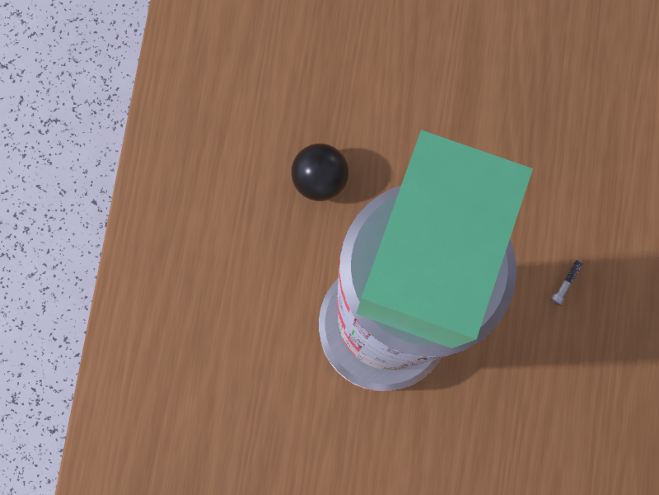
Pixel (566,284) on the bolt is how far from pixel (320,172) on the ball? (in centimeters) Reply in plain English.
18.4 centimeters or so.
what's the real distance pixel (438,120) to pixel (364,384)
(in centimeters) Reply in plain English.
~19.6 centimeters
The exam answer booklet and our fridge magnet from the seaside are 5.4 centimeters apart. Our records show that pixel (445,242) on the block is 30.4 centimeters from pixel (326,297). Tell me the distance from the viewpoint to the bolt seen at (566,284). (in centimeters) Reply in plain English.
59.6 centimeters from the camera.
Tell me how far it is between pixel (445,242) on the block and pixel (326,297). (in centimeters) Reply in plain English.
30.4 centimeters
